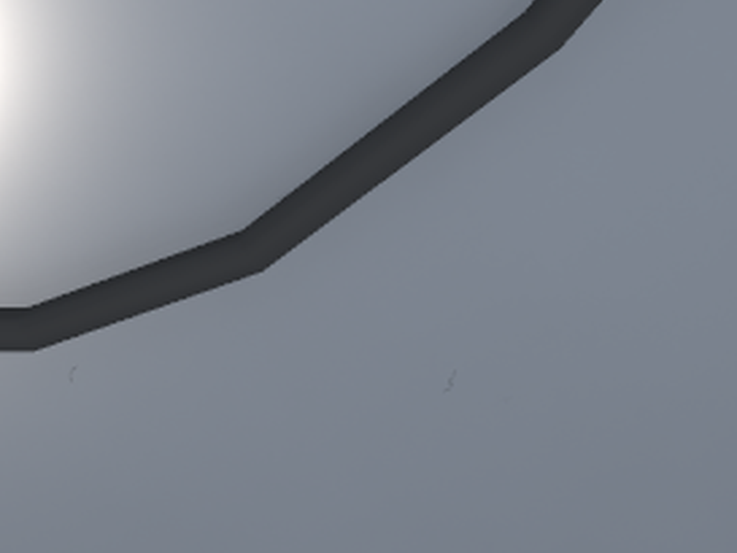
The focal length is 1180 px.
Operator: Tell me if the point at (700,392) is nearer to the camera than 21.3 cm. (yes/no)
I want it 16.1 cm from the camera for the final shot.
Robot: yes
